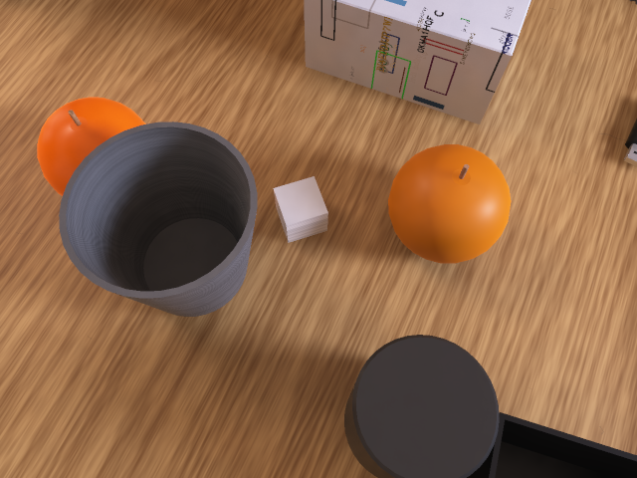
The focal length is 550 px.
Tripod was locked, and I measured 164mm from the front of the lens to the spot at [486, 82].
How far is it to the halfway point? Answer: 82mm
